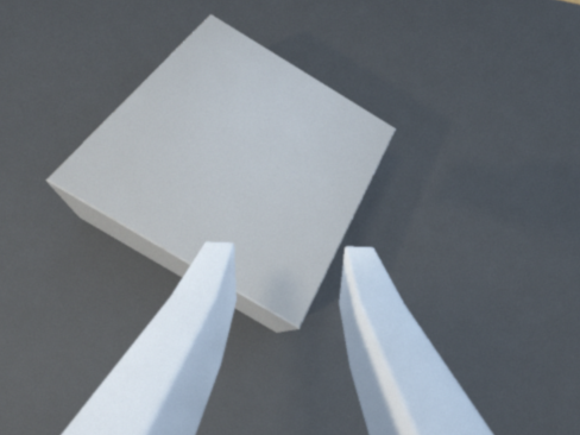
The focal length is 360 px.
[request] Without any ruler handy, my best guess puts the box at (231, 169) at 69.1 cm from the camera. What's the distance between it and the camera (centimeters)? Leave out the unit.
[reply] 17.2
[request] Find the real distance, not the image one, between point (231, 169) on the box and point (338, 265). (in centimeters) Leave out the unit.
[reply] 9.3
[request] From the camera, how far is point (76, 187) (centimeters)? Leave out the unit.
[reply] 15.3
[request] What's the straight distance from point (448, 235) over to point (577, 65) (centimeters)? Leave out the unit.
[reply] 26.2
